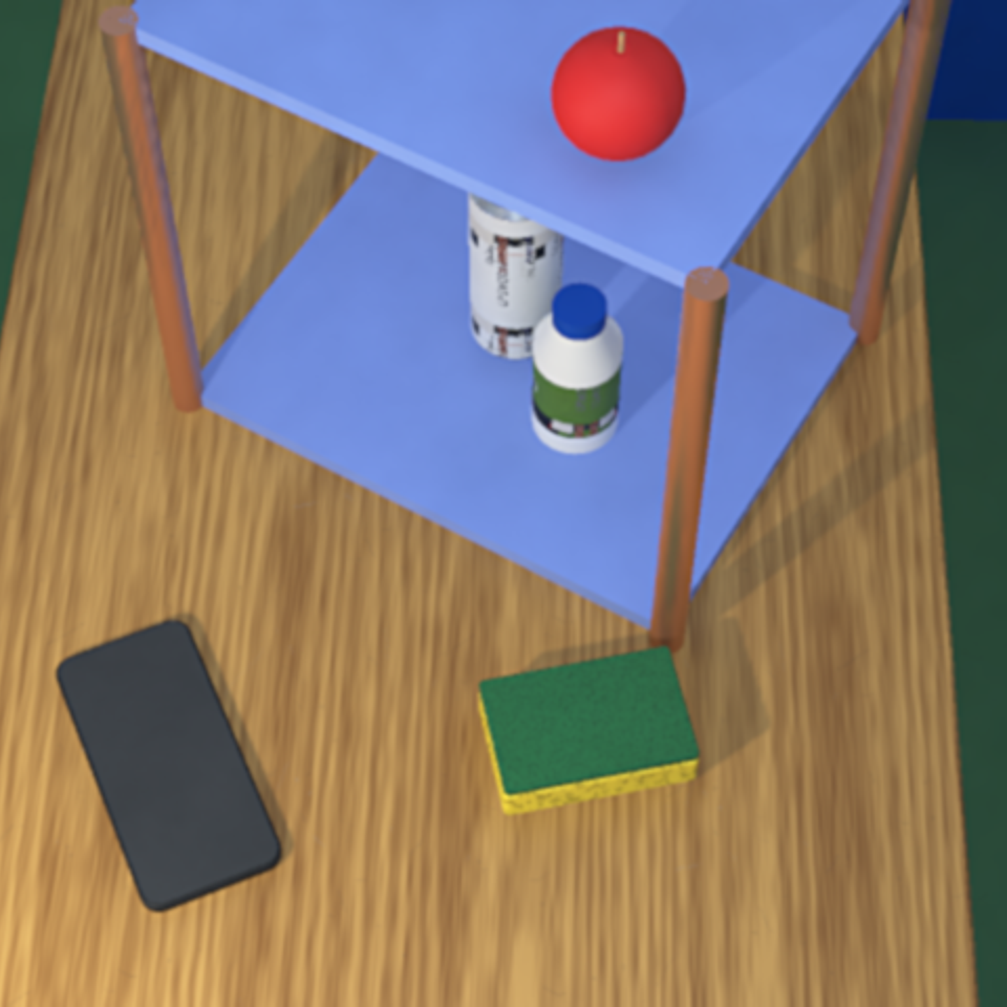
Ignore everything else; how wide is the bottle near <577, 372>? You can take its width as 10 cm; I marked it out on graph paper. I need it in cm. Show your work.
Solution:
Real size = 10.0 cm (your figure)
No estimate is needed, so the answer is 10.0 cm.
